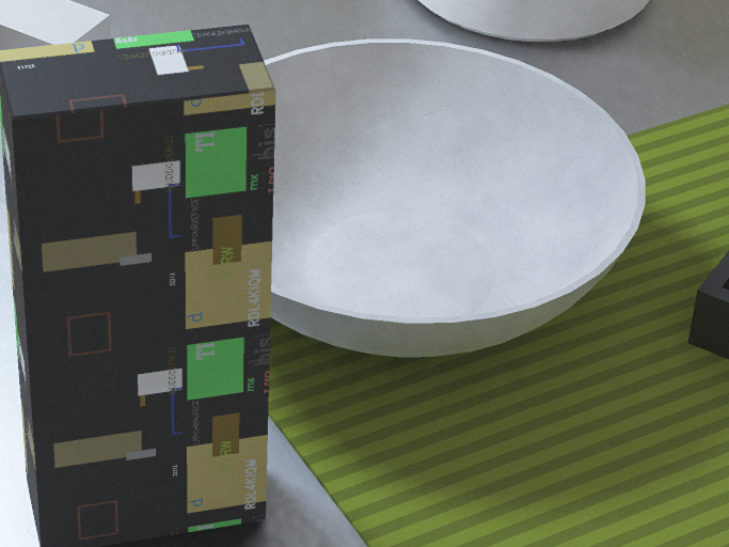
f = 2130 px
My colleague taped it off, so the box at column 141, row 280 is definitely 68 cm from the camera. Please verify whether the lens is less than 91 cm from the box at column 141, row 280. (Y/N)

Y

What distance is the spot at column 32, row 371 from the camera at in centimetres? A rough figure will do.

69 cm.

